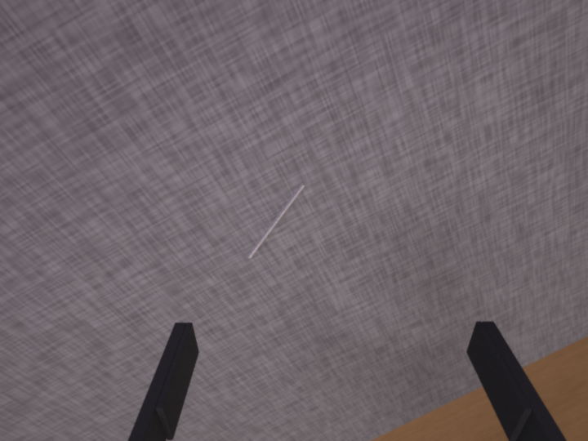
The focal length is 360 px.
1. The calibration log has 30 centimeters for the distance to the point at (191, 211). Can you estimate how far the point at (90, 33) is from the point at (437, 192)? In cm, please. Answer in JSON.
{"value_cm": 30.3}
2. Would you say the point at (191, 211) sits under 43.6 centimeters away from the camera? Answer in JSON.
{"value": true}
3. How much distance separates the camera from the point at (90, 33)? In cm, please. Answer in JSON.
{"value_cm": 22.6}
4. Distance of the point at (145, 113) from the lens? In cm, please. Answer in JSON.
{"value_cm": 25.6}
